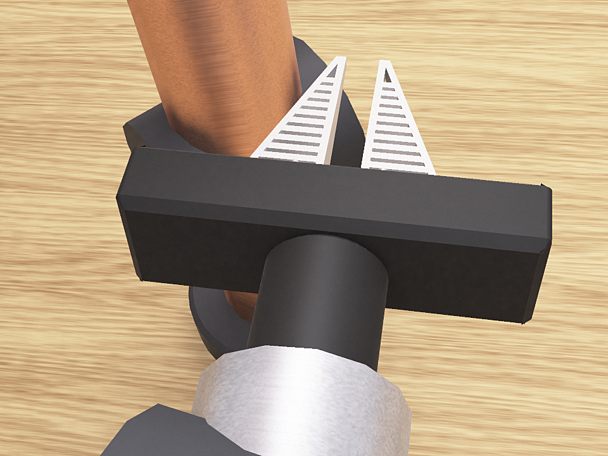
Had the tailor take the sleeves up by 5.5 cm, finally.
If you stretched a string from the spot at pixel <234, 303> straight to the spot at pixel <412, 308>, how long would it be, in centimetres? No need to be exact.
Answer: About 30 cm, straight-line.
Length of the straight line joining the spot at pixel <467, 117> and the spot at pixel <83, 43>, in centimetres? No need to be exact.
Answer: Straight line: 35 cm.
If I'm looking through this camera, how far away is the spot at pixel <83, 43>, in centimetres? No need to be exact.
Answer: About 91 cm from the camera.
